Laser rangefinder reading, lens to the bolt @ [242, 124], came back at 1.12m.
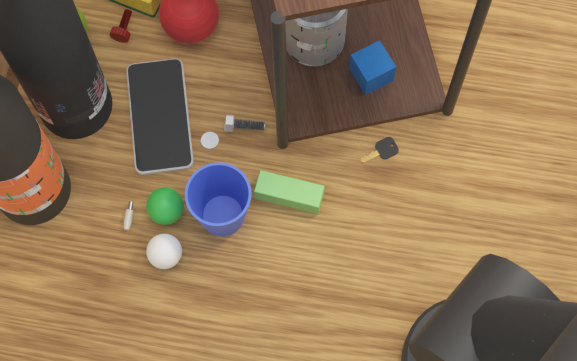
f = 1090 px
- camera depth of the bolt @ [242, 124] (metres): 1.12
